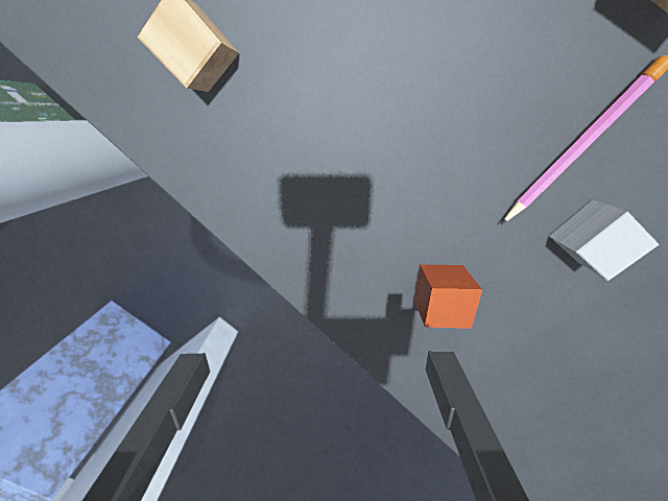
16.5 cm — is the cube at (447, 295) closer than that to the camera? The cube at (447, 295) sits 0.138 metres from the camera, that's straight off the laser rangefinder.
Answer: yep
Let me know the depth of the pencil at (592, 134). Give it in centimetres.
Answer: The camera is 12.2 cm from the pencil at (592, 134).
